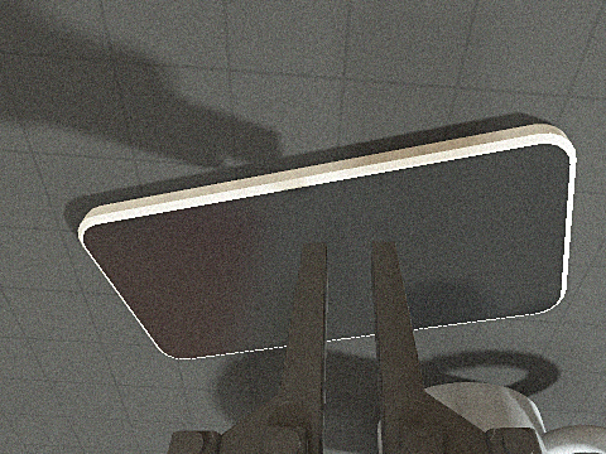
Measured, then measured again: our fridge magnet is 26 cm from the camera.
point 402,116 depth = 13 cm.
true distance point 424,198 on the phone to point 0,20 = 11.3 cm.
